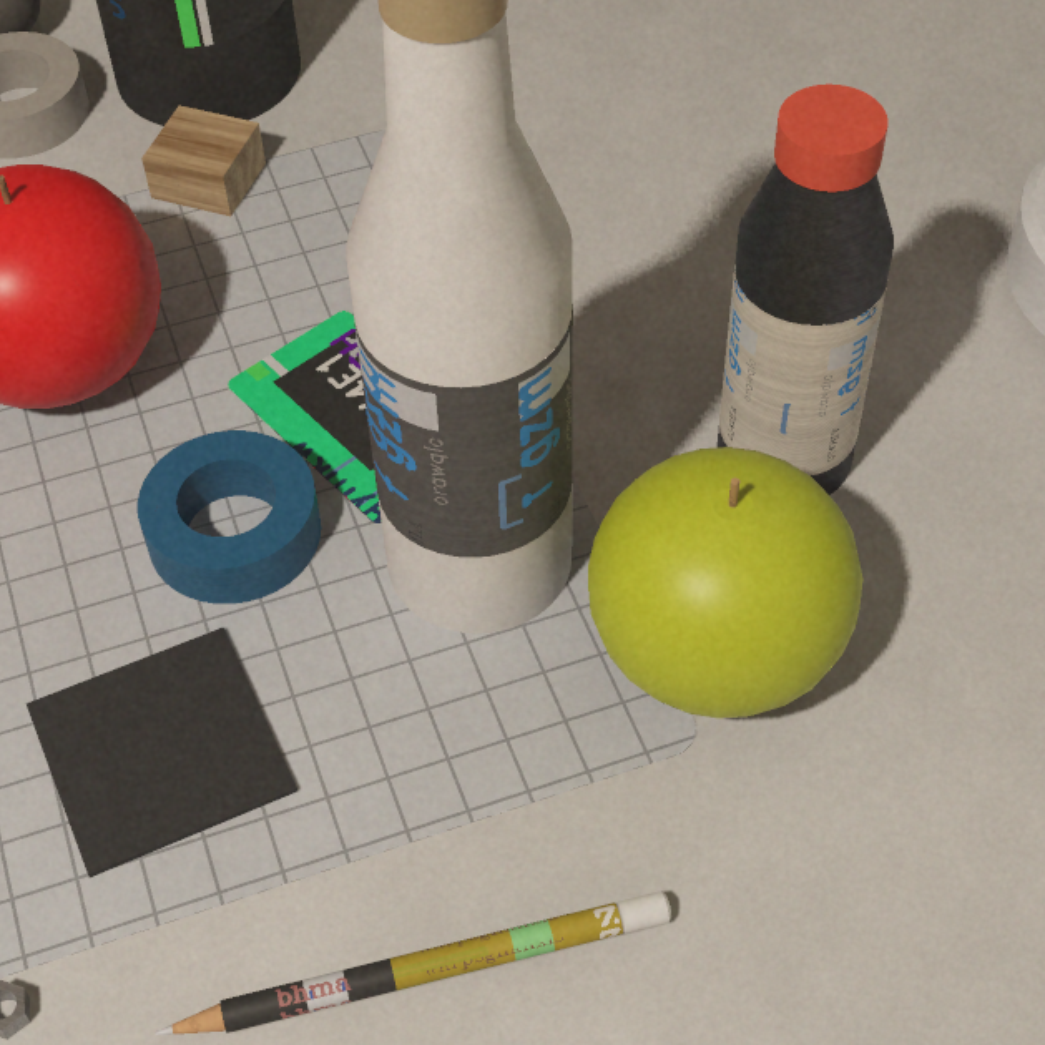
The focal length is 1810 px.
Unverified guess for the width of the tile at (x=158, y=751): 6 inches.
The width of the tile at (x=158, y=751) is 2.5 inches.
